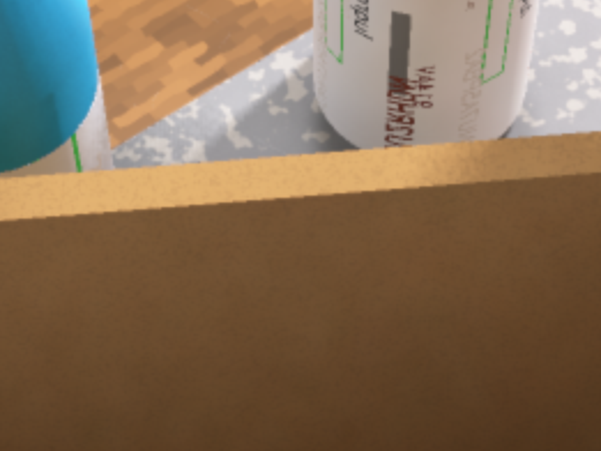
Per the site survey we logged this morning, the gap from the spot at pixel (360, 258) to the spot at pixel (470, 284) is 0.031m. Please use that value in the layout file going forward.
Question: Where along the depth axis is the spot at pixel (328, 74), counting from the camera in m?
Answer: 0.63 m from the camera.

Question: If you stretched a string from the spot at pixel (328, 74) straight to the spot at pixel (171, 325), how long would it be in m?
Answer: 0.17 m

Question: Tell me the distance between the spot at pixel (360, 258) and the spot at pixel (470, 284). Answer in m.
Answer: Straight line: 0.031 m.

